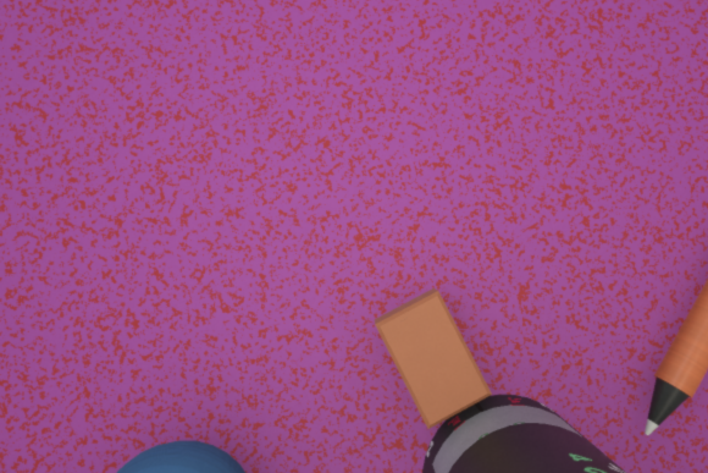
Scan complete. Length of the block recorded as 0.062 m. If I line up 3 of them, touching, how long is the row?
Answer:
0.186 m.
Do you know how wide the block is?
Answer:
0.037 m.
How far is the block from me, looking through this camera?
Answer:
0.335 m.
